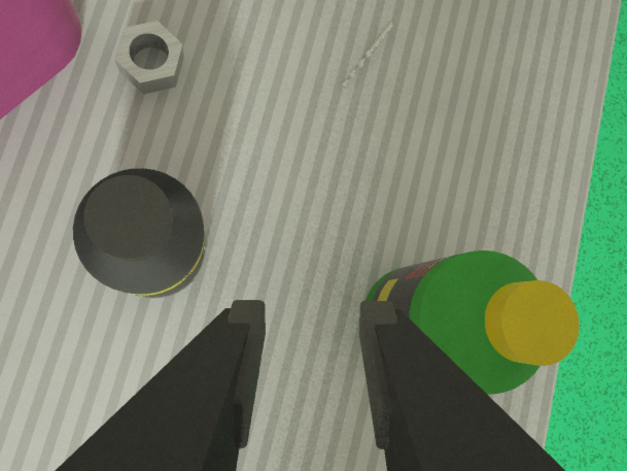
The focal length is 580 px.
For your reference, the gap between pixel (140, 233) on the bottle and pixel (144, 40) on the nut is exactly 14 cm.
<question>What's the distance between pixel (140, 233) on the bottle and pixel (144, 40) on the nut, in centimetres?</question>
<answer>14 cm</answer>
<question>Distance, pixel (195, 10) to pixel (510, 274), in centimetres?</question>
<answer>20.4 cm</answer>
